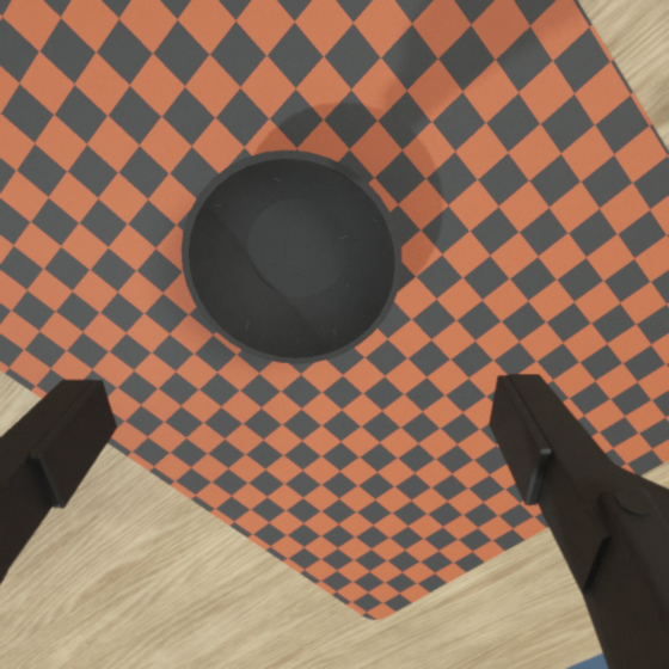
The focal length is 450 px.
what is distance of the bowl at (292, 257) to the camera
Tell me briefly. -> Looks like 20.9 centimetres.
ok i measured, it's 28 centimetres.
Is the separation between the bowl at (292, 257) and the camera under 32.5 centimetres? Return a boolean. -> True
